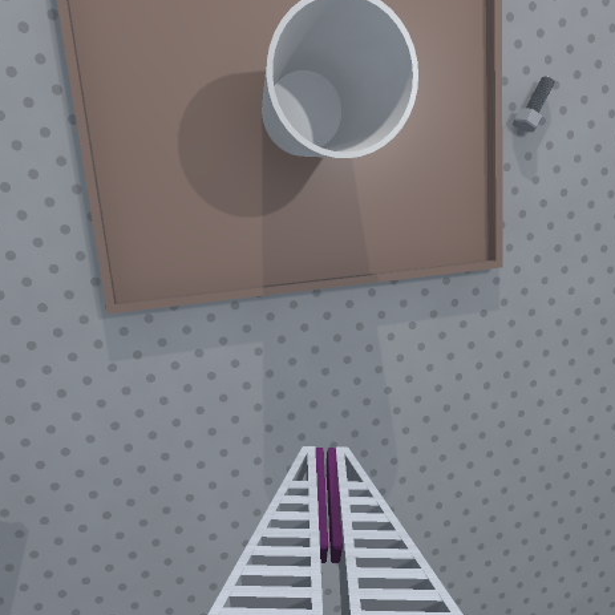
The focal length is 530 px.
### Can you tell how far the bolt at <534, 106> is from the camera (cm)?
Its depth is about 38 centimetres.

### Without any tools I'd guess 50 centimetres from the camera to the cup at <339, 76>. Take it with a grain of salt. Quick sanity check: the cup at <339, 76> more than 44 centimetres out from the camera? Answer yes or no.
no

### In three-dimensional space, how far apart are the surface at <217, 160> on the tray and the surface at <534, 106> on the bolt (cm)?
Around 22 centimetres.

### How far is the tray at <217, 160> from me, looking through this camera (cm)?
Maybe 34 centimetres.

